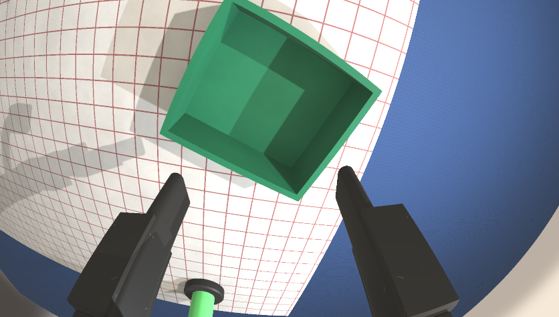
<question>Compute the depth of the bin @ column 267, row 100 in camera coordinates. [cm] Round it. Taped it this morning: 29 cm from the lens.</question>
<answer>29 cm</answer>
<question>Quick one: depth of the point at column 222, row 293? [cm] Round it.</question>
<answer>approximately 48 cm</answer>
